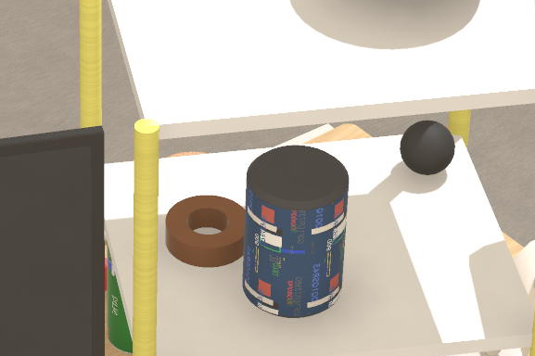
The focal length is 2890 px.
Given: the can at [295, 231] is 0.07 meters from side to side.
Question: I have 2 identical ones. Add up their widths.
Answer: 0.14 meters

